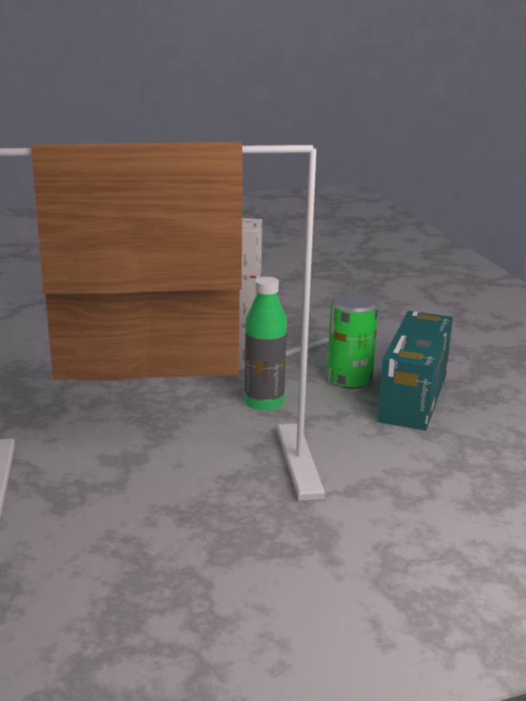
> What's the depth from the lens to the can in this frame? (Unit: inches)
50
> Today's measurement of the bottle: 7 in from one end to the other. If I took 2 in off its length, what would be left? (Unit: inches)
5
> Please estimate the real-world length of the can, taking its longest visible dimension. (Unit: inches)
5
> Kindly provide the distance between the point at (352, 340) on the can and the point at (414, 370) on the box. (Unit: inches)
5
